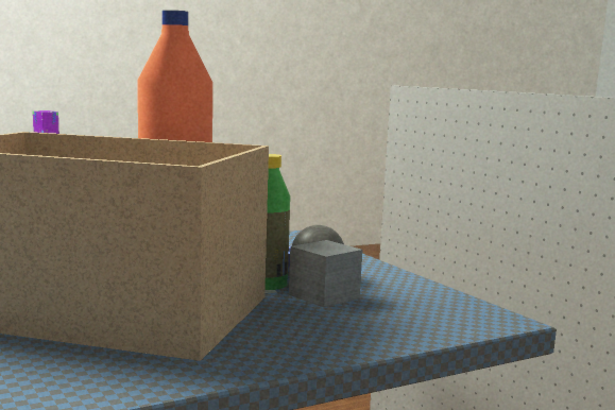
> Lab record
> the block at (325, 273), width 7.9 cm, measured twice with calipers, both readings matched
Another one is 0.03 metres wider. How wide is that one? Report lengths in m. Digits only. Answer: 0.109
